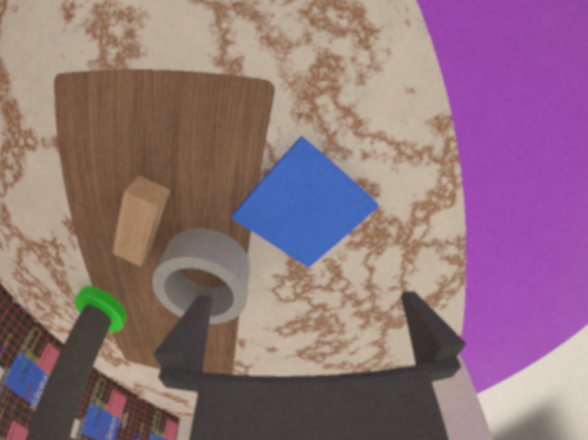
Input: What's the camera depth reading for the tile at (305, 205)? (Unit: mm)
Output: 264 millimeters
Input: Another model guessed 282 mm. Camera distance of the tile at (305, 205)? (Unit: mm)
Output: 264 millimeters
